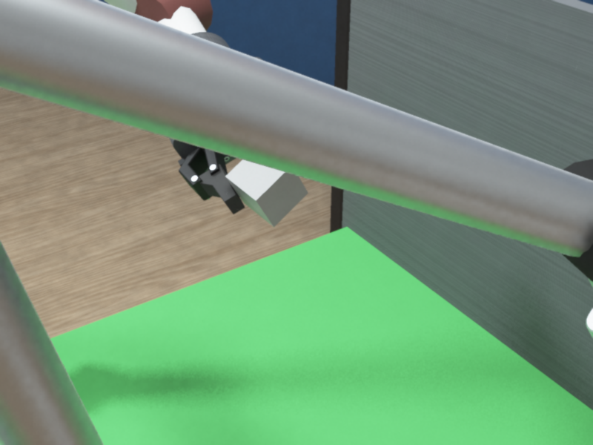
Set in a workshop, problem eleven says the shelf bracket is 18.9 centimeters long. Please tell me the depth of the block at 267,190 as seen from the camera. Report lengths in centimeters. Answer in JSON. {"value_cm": 51.5}
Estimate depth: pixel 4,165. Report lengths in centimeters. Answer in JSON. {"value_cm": 301.1}
